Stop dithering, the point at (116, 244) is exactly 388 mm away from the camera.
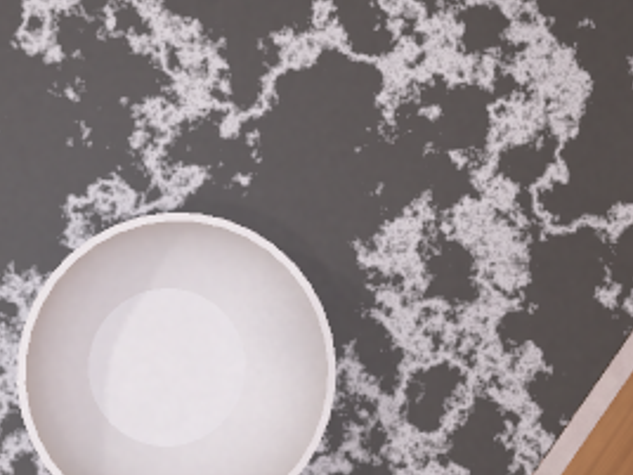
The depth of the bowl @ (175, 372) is 414 mm.
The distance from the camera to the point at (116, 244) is 388 mm.
